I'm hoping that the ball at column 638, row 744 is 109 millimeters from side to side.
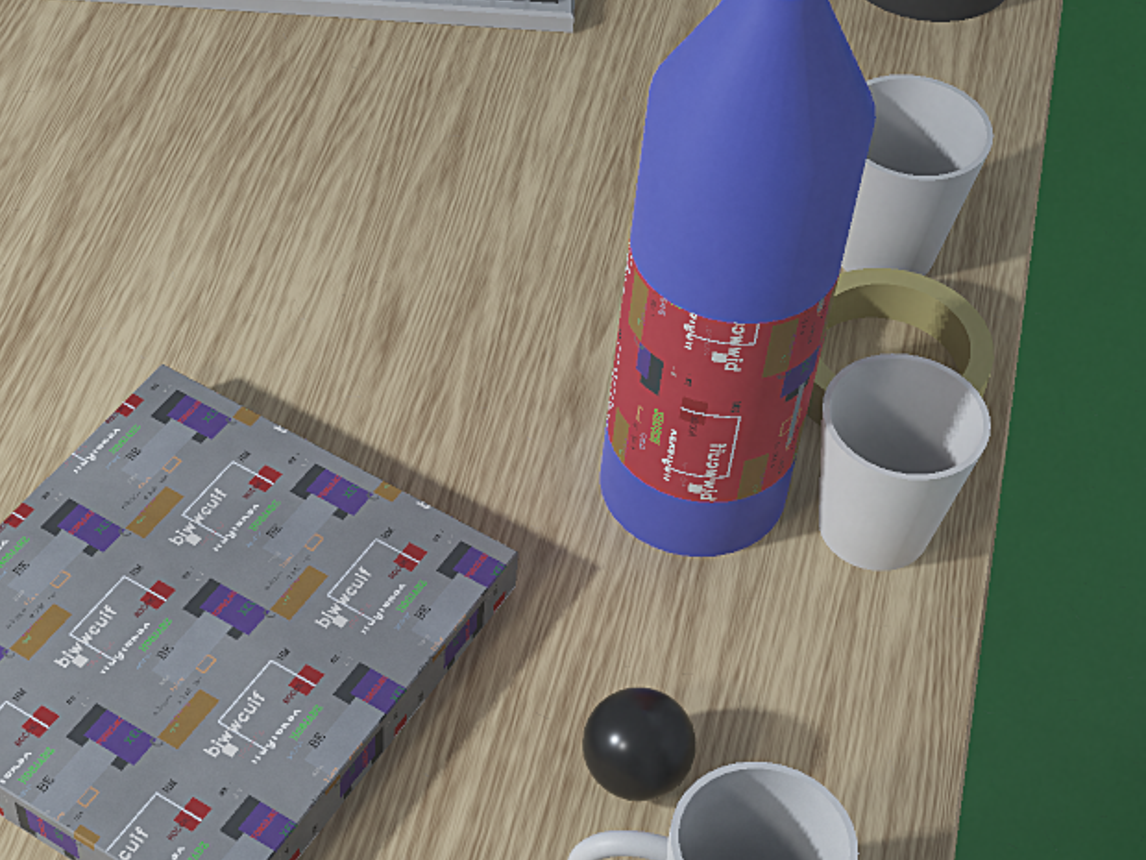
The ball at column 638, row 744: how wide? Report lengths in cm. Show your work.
Depth ≈ 90.6 cm
Edge pixels: (583, 743), (695, 743)
Size in the image = 695 − 583 = 112 px
Focal length ≈ 2200 px
Actual size = depth × size in the image ÷ focal length = 90.6 × 112 ÷ 2200 = 4.6 cm
